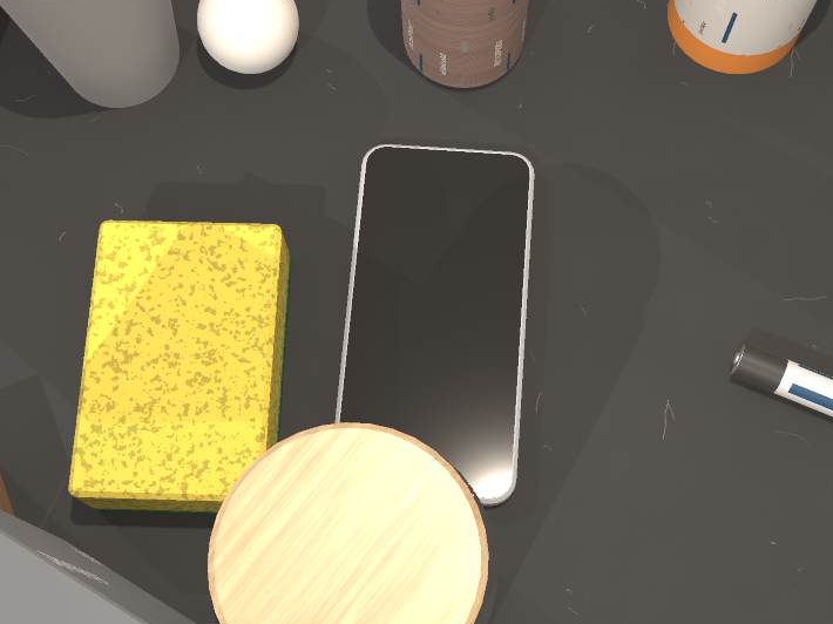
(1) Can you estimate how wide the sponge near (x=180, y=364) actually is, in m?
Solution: 0.075 m
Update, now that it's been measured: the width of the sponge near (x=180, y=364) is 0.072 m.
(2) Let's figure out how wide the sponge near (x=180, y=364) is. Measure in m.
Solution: 0.072 m
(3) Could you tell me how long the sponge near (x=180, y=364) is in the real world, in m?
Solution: 0.109 m
